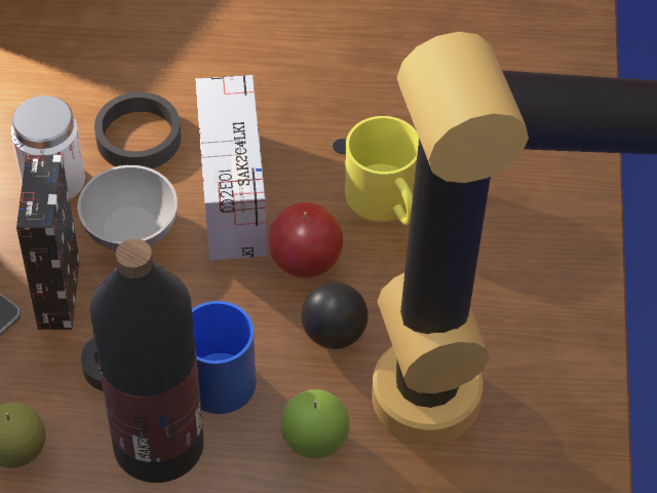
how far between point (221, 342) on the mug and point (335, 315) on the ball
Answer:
0.12 meters
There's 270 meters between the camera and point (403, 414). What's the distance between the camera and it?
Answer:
Roughly 1.8 meters. The 270 meters figure must have the wrong number or unit.
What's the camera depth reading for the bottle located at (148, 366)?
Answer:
1.63 meters
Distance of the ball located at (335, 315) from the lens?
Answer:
1.83 meters
